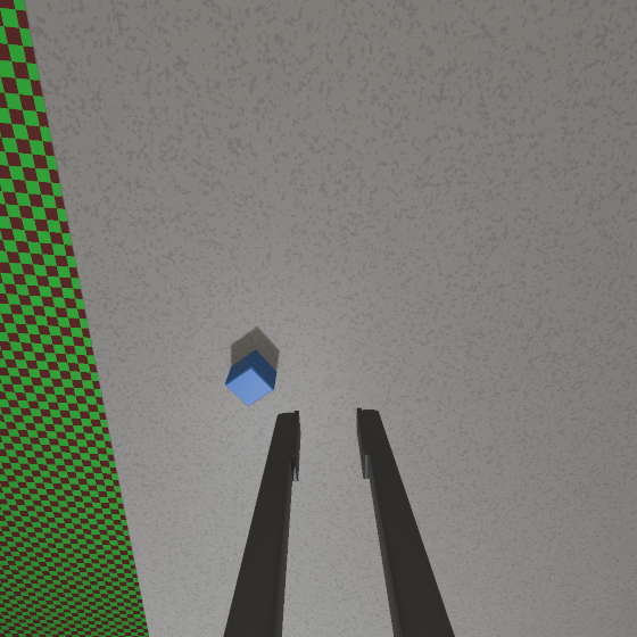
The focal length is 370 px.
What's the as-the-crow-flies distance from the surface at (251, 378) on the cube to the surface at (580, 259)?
Looks like 11.9 inches.
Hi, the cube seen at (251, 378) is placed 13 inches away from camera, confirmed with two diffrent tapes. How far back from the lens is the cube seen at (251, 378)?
It's 13 inches away.
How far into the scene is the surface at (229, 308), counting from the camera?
The depth is 13.2 inches.
